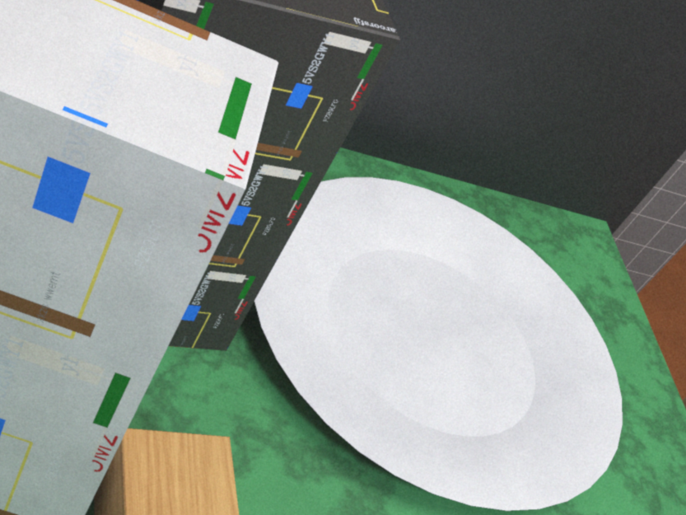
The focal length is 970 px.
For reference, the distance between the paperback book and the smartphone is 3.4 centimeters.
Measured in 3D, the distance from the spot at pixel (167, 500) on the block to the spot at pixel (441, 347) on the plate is 20.8 centimeters.
